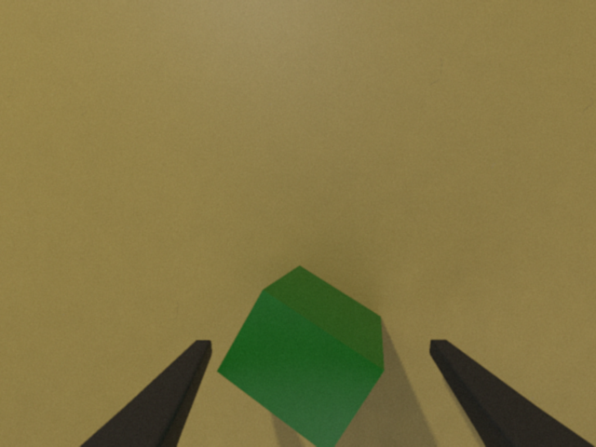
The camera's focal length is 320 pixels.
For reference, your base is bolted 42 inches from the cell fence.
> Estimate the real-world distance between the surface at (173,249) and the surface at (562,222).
Around 7.5 inches.
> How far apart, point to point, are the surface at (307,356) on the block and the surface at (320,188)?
My estimate is 3.3 inches.
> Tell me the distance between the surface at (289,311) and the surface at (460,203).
Estimated: 3.7 inches.
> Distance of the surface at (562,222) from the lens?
5.4 inches.
